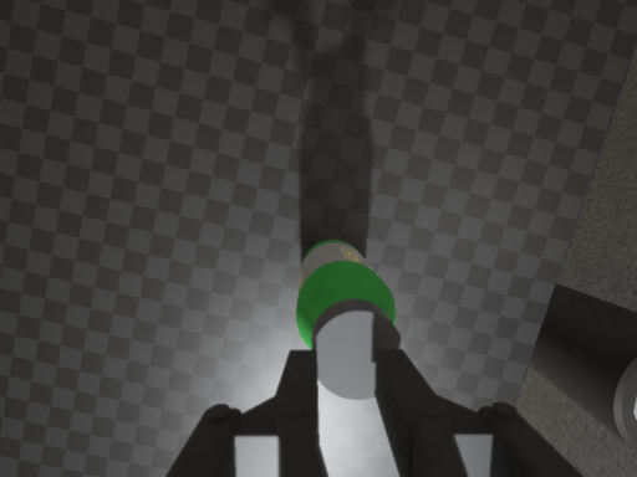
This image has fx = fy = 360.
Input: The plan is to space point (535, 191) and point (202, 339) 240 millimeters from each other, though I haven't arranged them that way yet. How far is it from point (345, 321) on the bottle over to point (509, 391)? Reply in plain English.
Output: Measured point to point, point (345, 321) on the bottle and point (509, 391) are 207 millimeters apart.
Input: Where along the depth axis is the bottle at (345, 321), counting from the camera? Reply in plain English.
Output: The camera is separated from the bottle at (345, 321) by 112 millimeters.
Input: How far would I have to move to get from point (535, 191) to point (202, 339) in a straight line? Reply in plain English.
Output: Measured in 3D, the distance from point (535, 191) to point (202, 339) is 244 millimeters.
